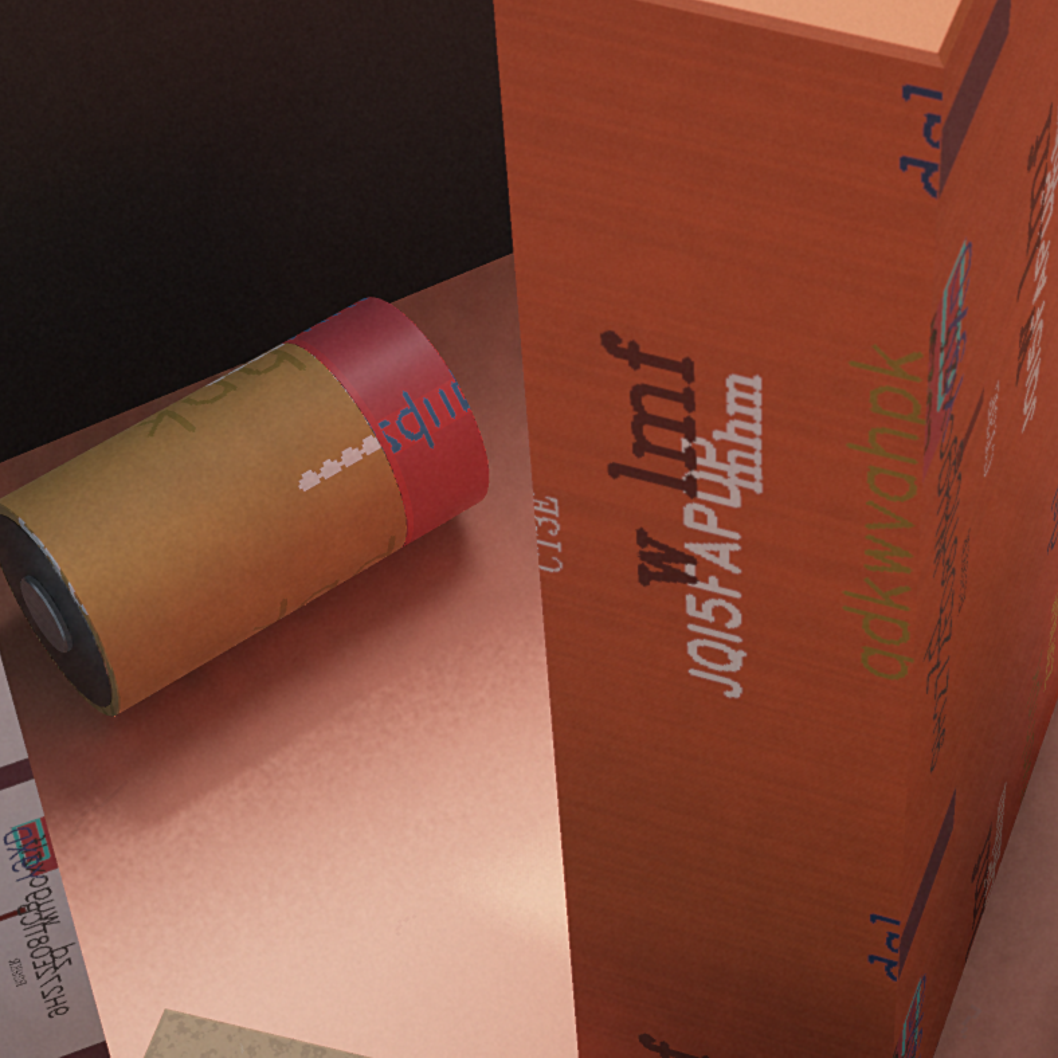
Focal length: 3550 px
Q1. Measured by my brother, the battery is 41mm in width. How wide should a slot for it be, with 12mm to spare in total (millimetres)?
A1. 53

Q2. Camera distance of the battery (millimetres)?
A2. 601

